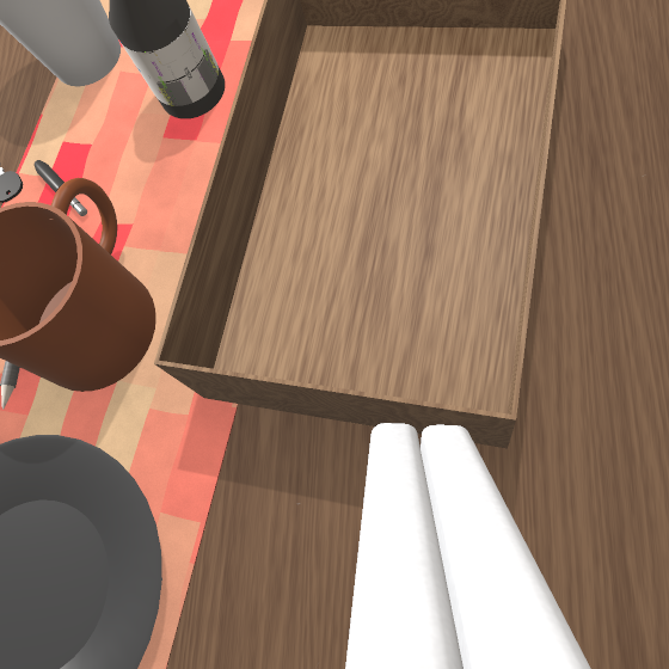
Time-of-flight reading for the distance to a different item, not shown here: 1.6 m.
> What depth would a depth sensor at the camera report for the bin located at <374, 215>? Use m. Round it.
About 0.43 m
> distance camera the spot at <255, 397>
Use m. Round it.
About 0.38 m
